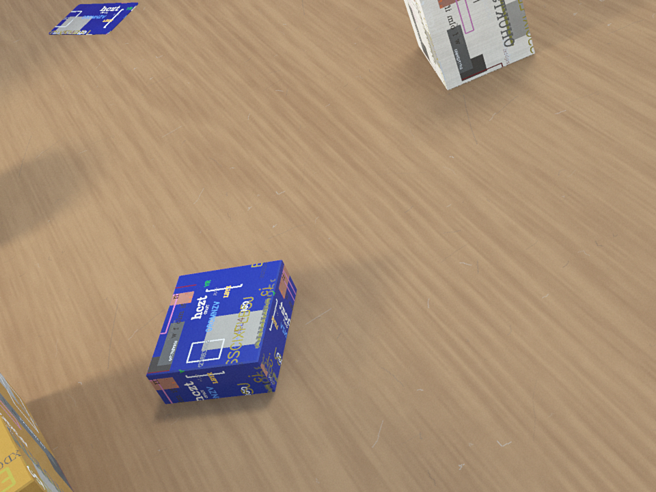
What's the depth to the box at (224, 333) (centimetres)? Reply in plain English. It's about 58.5cm away.
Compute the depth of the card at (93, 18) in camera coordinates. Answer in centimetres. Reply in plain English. 103.4cm from the camera.
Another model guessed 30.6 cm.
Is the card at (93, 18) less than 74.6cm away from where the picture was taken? No
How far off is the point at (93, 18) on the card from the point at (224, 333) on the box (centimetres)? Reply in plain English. I get 55.5cm.
